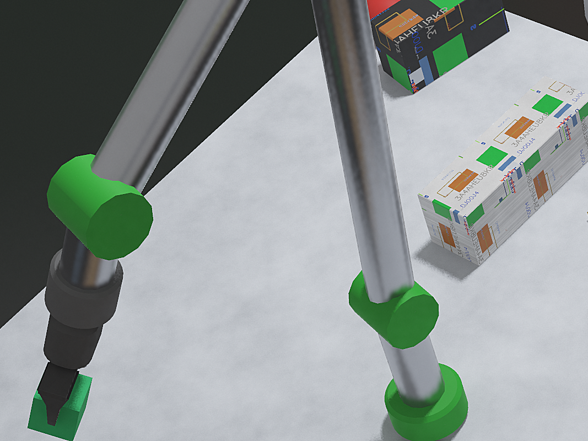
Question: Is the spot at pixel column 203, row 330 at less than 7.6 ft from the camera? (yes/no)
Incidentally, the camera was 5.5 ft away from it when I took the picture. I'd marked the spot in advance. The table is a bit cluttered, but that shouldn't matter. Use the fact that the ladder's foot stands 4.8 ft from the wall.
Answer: Yes.

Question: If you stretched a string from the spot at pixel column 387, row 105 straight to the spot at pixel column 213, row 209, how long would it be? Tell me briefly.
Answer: 0.5 ft

